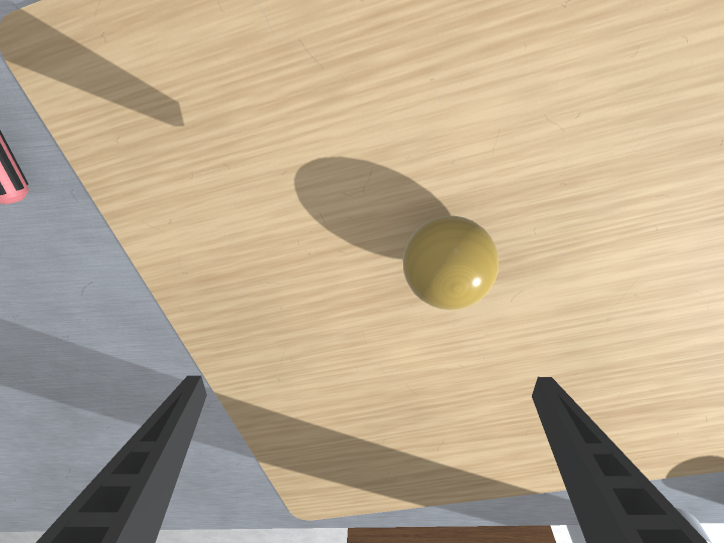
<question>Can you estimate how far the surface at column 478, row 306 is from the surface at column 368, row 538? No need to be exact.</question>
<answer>137 centimetres</answer>
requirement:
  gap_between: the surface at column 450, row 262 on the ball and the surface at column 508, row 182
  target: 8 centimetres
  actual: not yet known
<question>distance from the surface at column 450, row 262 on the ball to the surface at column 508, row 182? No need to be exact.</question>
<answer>It comes to 5 centimetres.</answer>
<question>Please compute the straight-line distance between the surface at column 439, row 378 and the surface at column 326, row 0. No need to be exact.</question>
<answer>~19 centimetres</answer>
